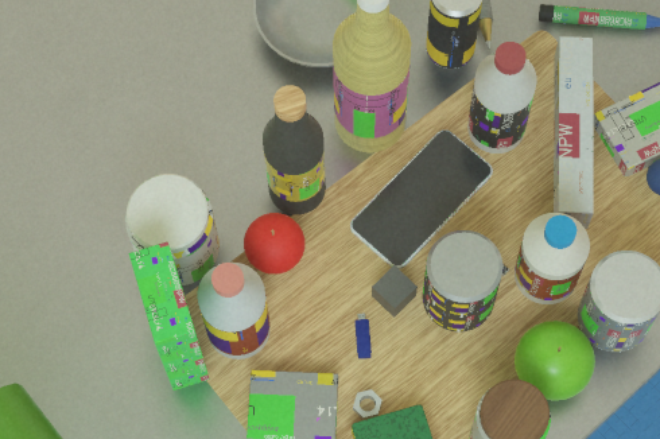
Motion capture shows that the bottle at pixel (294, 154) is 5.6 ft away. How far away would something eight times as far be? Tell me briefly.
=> That would be 44.8 ft.
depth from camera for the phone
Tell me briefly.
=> The phone is at a depth of 6.1 ft.
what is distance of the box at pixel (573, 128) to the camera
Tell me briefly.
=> The box at pixel (573, 128) sits 6 ft from the camera.
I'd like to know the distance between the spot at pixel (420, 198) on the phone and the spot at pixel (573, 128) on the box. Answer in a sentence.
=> Measured point to point, the spot at pixel (420, 198) on the phone and the spot at pixel (573, 128) on the box are 0.6 ft apart.
